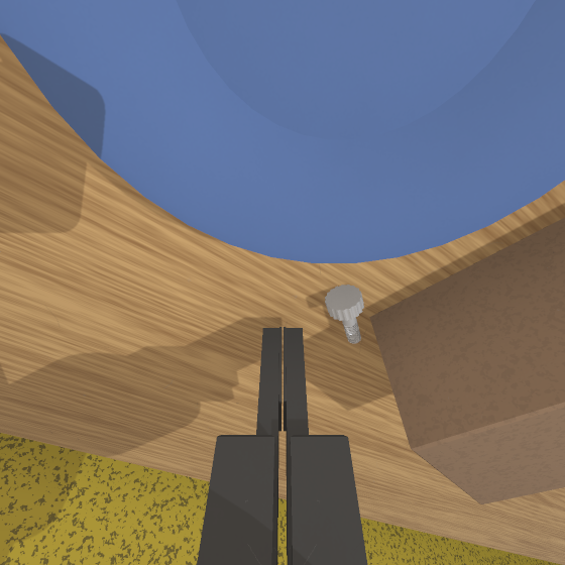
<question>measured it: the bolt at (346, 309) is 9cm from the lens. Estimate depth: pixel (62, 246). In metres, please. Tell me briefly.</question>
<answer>Depth: 0.089 meters.</answer>
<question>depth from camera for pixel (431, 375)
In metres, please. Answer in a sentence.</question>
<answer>The depth is 0.08 meters.</answer>
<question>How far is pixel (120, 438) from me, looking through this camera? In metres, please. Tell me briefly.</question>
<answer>0.162 meters from the camera.</answer>
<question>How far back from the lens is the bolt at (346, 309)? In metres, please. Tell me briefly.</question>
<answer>According to the information above, 0.09 meters.</answer>
